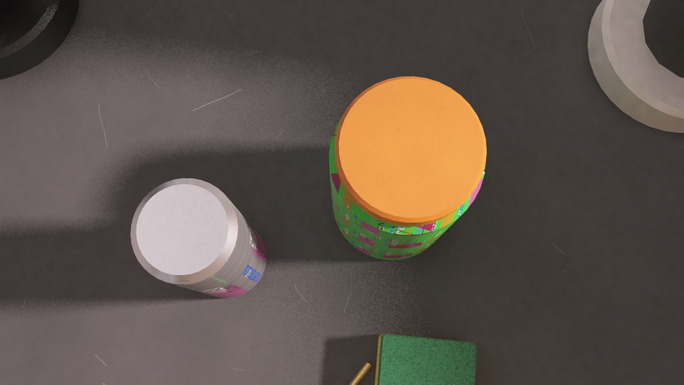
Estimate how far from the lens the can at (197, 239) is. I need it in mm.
The camera is 323 mm from the can at (197, 239).

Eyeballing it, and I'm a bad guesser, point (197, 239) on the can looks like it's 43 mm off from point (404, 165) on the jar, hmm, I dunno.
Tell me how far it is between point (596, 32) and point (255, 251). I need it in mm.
Estimated: 283 mm.

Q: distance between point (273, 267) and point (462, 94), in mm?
I get 184 mm.

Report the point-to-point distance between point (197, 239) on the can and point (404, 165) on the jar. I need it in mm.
Around 107 mm.

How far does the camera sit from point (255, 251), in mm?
The camera is 395 mm from point (255, 251).

